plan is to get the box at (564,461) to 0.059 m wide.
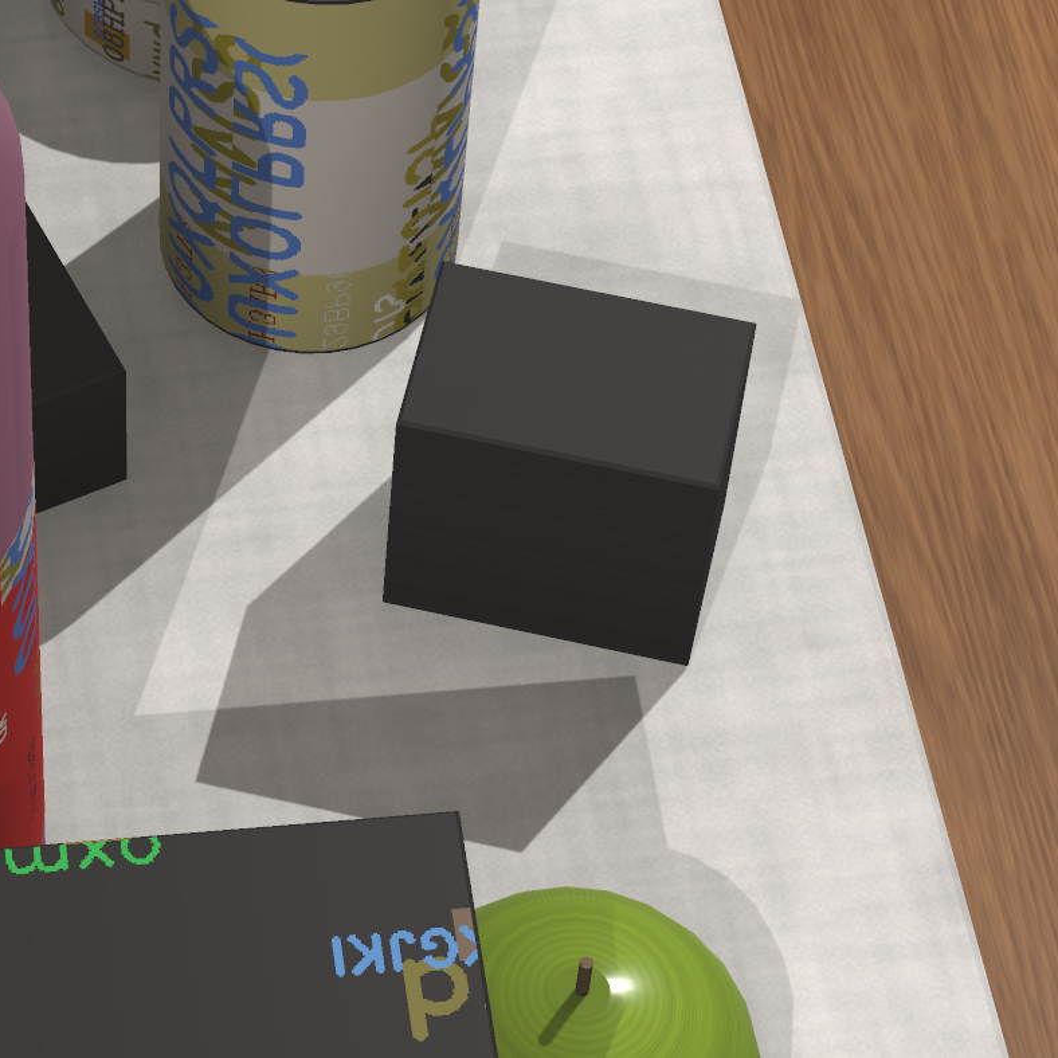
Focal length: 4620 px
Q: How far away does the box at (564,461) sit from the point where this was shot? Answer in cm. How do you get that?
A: True span ≈ 6.6 cm
Endpoints: (396, 429), (725, 495)
Span in the image = sqrt((725 - 396)^2 + (495 - 429)^2) = 336 px
Distance = focal length * true span / span in the image = 4620 * 6.6 / 336 = 90.8 cm
